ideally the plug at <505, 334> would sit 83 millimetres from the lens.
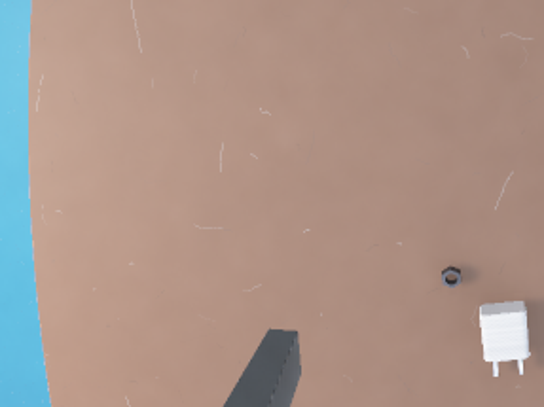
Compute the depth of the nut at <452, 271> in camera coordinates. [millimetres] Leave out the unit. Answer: 452
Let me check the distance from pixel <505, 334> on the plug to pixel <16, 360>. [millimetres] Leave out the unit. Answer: 1419
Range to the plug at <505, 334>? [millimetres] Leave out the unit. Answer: 449
